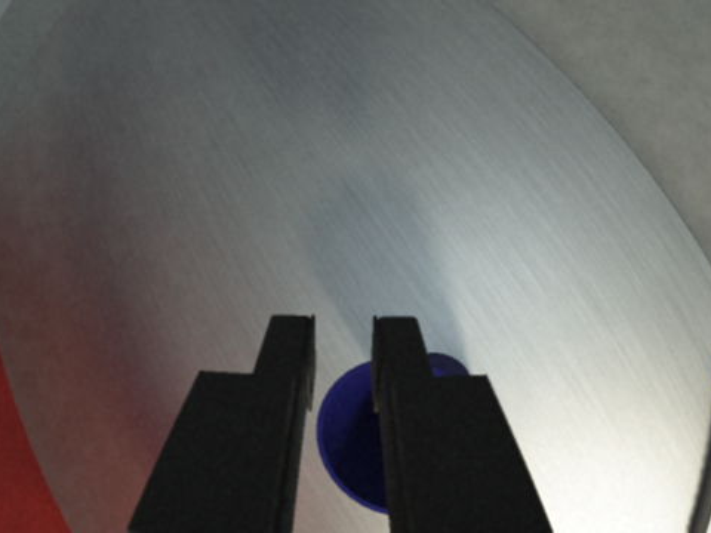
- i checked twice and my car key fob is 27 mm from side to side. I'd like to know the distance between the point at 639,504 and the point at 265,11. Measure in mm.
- 467 mm.
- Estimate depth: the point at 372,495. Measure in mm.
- 176 mm.
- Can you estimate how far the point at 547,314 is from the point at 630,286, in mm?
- 55 mm.
